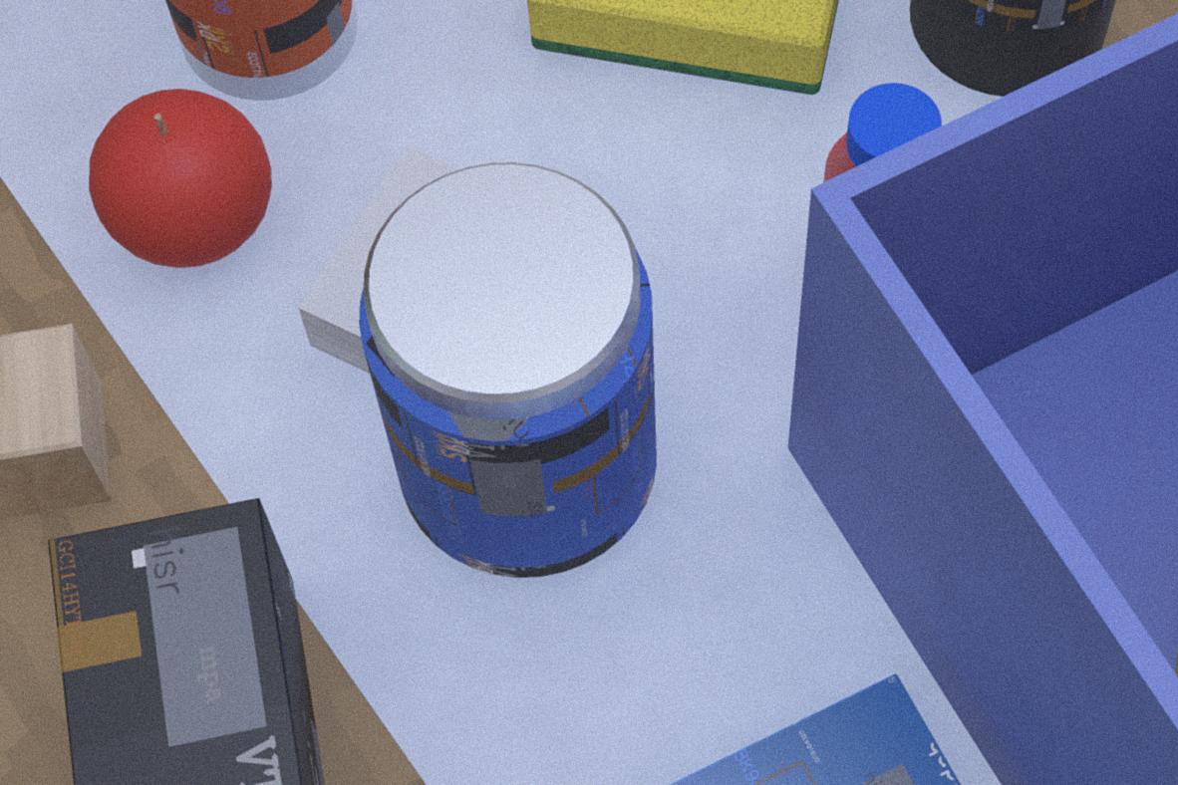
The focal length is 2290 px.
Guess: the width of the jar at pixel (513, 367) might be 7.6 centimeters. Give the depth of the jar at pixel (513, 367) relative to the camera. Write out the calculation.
True size ≈ 8.5 cm
Endpoints: (370, 374), (653, 366)
Size in the image = √((653 − 370)² + (374 − 366)²) = 283 px
Distance = focal length × true size ÷ size in the image = 2290 × 8.5 ÷ 283 = 68.8 cm
